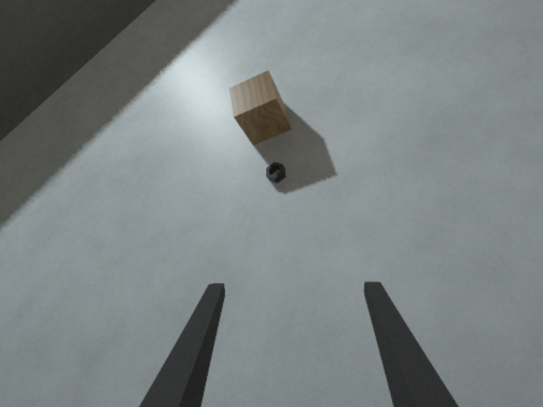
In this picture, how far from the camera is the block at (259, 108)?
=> Approximately 0.228 metres
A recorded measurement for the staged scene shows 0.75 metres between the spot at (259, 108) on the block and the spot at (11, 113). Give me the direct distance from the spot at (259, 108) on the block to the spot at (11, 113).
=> 0.75 metres
